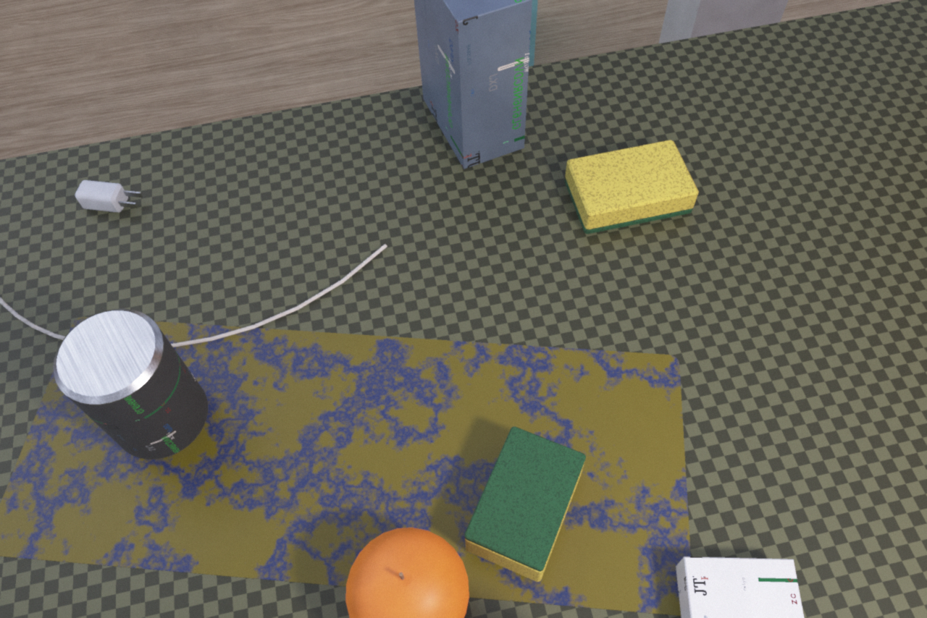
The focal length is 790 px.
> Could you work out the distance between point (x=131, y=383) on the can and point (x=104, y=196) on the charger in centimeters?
27.5 centimetres.
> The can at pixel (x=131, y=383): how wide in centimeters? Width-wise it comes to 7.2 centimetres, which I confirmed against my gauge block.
7.2 centimetres.
